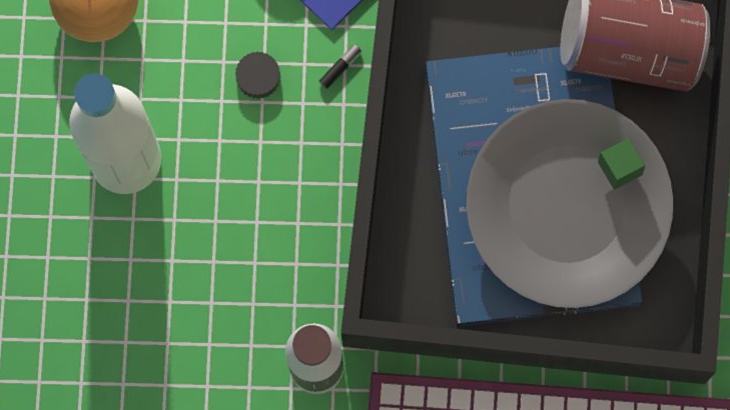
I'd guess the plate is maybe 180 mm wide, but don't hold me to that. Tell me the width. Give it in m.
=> 0.17 m
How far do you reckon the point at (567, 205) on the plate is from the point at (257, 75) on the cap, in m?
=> 0.28 m
